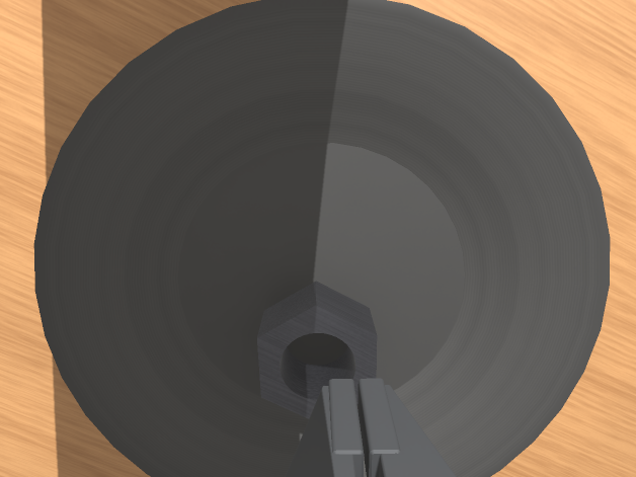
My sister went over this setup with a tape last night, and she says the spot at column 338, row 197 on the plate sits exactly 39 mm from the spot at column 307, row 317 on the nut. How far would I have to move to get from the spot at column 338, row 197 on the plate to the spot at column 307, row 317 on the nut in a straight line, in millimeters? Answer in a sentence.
The direct distance between the spot at column 338, row 197 on the plate and the spot at column 307, row 317 on the nut works out to 39 mm.

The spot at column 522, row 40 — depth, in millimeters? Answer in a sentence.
The distance from the camera to the spot at column 522, row 40 is 127 mm.

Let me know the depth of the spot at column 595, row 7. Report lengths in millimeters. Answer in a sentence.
The z-distance from the camera to the spot at column 595, row 7 is 125 mm.

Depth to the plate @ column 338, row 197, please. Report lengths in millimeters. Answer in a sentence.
The depth of the plate @ column 338, row 197 is 137 mm.

